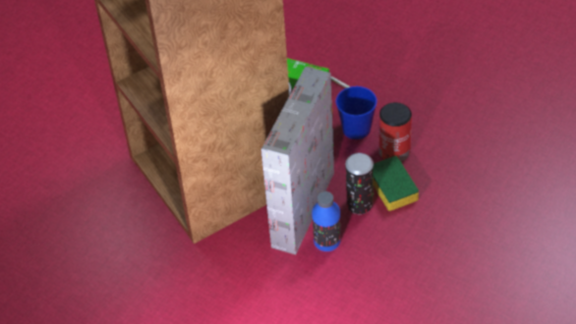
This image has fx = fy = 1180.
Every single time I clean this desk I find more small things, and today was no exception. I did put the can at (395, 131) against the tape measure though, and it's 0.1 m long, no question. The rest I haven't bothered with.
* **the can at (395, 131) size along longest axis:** 0.1 m
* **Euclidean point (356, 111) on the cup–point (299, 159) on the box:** 0.3 m
